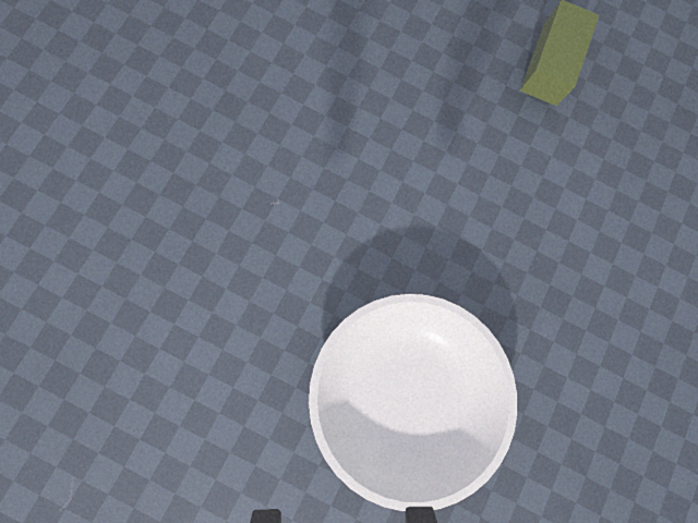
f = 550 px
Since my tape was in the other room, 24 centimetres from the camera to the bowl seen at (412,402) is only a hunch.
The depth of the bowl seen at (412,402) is 21 centimetres.
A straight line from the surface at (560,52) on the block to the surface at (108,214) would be 20 centimetres long.
